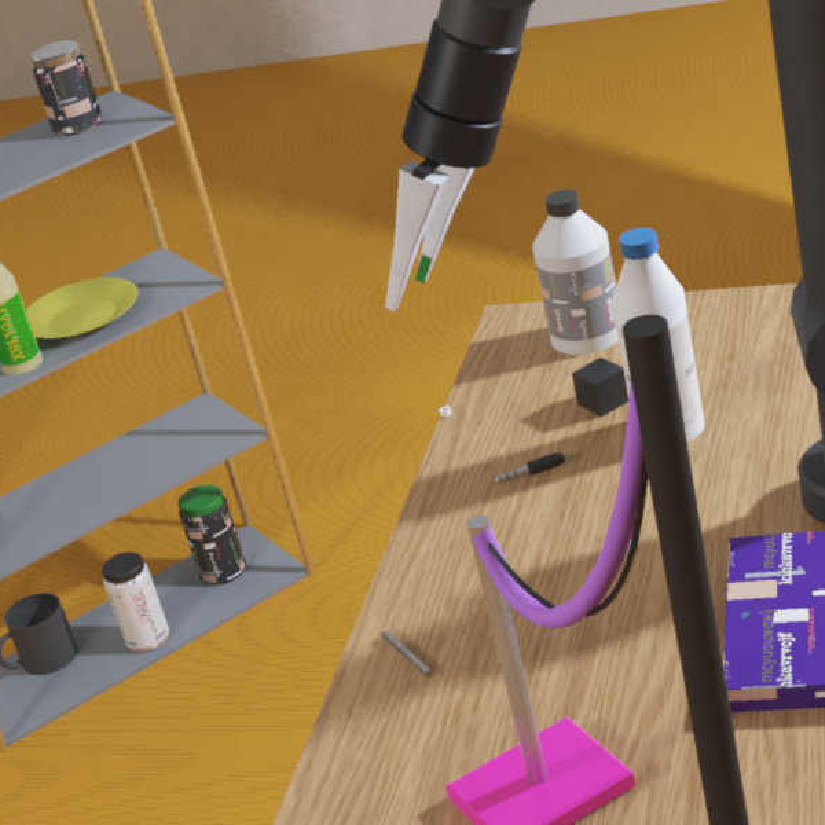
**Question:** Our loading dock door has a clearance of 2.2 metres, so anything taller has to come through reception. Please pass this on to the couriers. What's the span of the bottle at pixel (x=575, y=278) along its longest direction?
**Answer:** 0.15 metres

